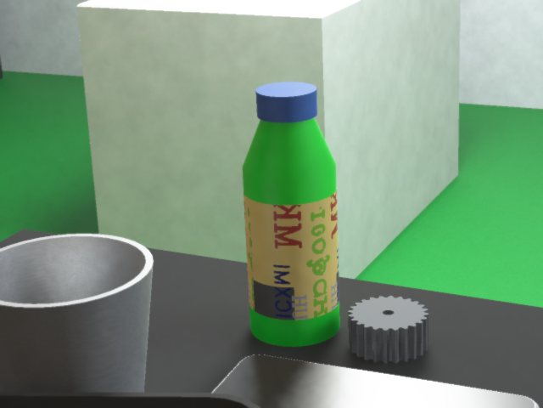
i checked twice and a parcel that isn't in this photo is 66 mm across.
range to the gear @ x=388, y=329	555 mm
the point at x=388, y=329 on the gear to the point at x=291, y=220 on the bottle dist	71 mm
